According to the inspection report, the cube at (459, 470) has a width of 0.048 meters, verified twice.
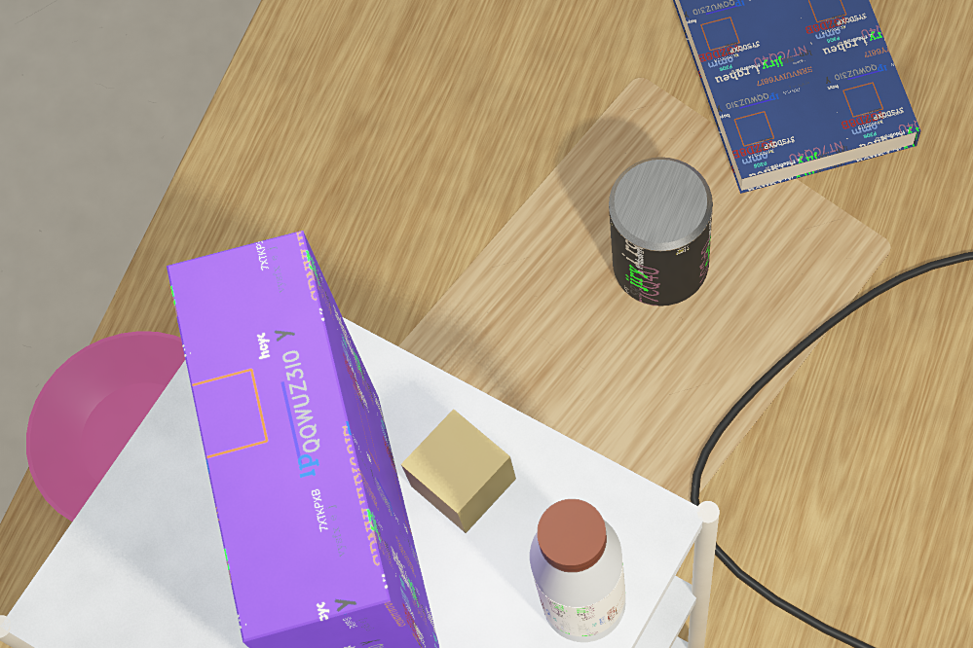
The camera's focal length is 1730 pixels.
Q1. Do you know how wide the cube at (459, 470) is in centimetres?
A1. 4.8

